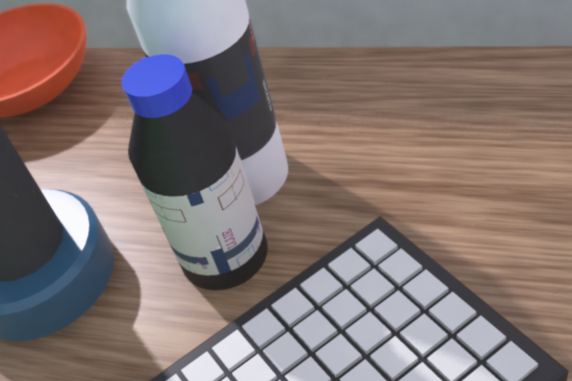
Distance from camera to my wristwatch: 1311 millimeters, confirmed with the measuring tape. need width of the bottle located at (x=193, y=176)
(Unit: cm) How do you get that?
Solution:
Depth ≈ 38.0 cm
Opposite edges: (145, 193), (237, 150)
Size in pixels = sqrt((237 - 145)^2 + (193 - 150)^2) = 102 px
Focal length ≈ 760 px
True size = depth * size in pixels / focal length = 38.0 * 102 / 760 = 5.1 cm
